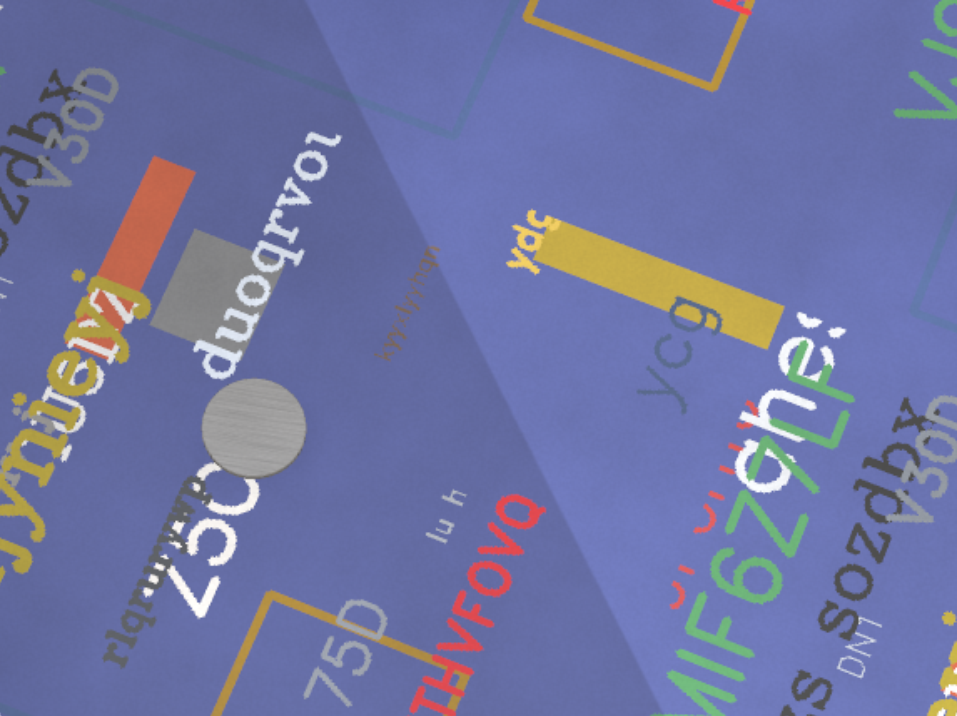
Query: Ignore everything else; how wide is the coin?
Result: ~0.023m
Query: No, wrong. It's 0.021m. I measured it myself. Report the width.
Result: 0.021m
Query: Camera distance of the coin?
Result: ~0.761m
